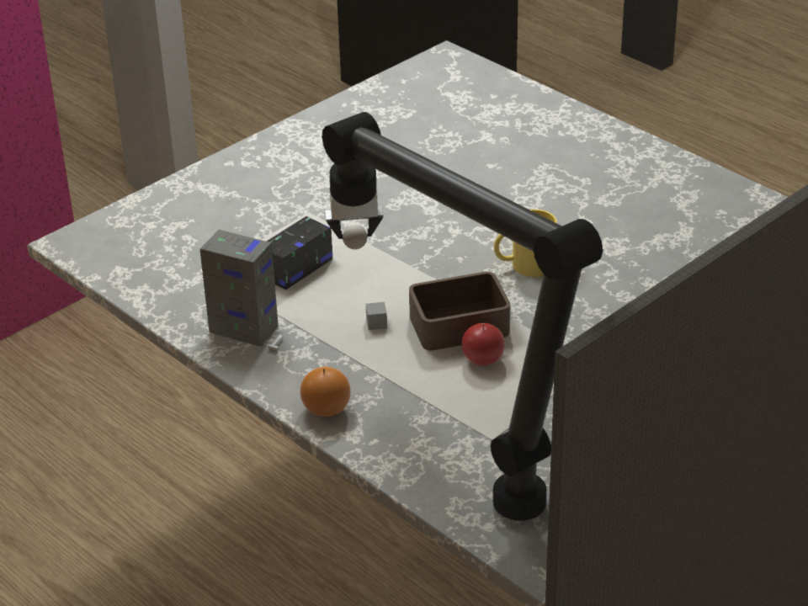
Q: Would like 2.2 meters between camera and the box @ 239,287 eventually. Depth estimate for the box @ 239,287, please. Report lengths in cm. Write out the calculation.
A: True size ≈ 11.8 cm
Edges: (204, 291), (274, 285)
Size in pixels = √((274 − 204)² + (291 − 285)²) = 70 px
Focal length ≈ 1700 px
Distance = focal length × true size ÷ size in pixels = 1700 × 11.8 ÷ 70 = 286.6 cm
